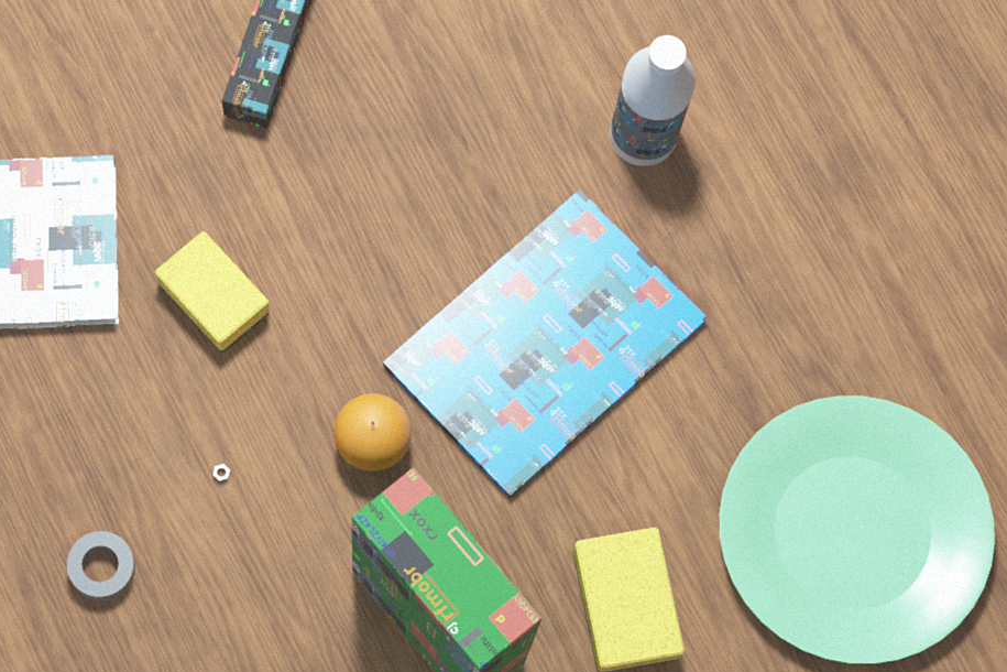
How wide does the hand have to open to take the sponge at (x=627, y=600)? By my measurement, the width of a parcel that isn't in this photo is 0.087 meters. 0.07 meters.
